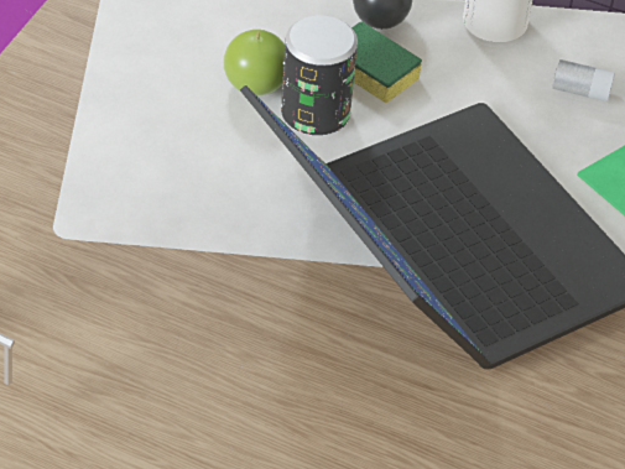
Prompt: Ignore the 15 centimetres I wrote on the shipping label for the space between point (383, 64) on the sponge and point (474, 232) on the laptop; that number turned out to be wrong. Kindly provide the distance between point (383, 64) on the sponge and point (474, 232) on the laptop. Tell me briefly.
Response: It comes to 24 centimetres.

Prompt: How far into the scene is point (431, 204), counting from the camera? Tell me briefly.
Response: 199 centimetres or so.

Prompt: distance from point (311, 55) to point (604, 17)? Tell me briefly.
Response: Straight line: 41 centimetres.

